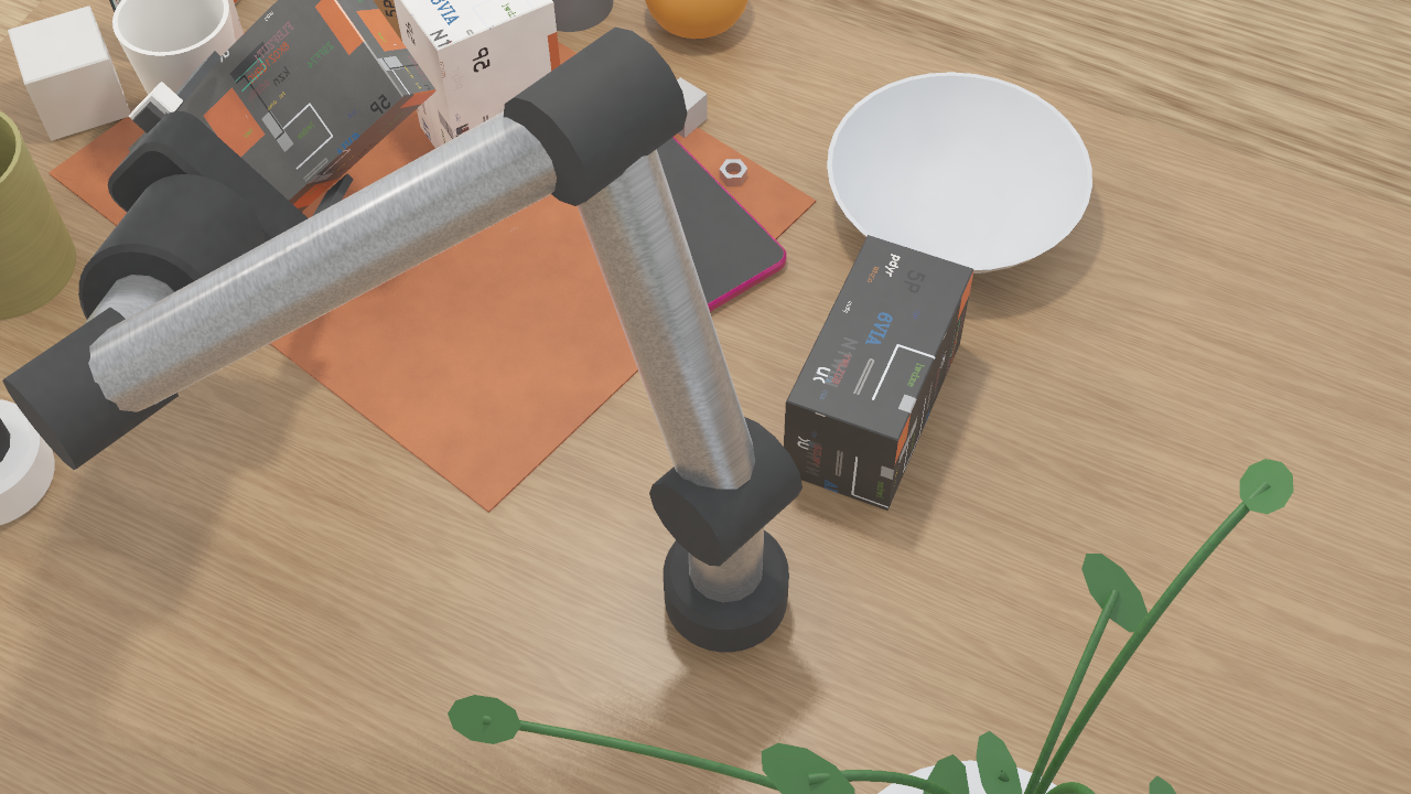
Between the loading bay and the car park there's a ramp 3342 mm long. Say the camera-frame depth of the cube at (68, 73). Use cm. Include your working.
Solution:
Real size ≈ 5.6 cm
Edge pixels: (26, 87), (110, 59)
Size in pixels = √((110 - 26)² + (87 - 59)²) = 89 px
Focal length ≈ 1730 px
Depth = focal length × real size / size in pixels = 1730 × 5.6 / 89 = 108.9 cm
